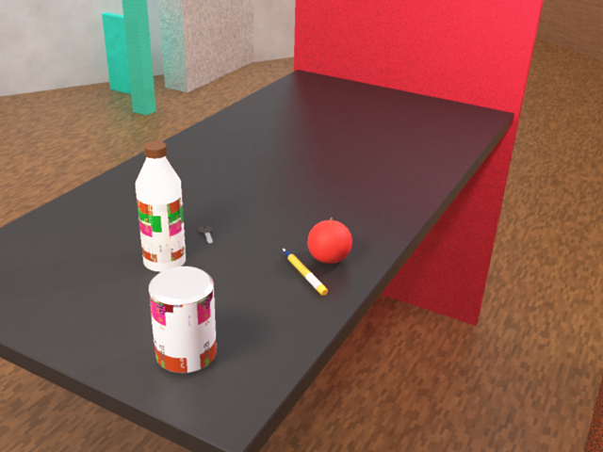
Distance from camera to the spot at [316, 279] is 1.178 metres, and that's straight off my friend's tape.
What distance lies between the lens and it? 1.178 metres
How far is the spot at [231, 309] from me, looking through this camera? 1.12 metres
